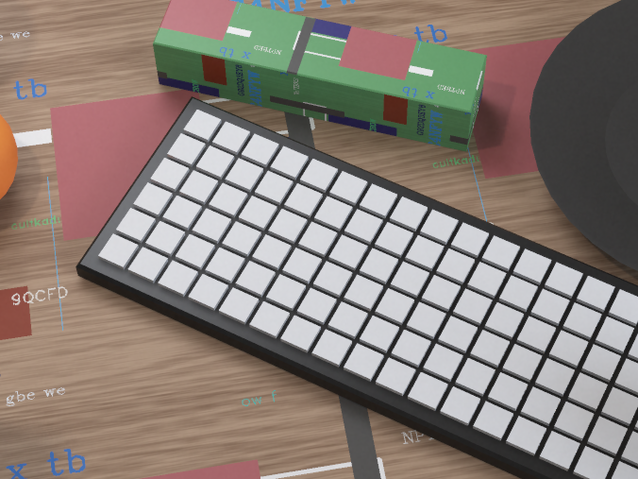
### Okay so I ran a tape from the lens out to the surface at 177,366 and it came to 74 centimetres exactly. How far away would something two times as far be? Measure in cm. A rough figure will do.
148 centimetres

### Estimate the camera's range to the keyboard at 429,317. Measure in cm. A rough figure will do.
About 74 centimetres

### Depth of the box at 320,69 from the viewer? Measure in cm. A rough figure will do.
About 78 centimetres

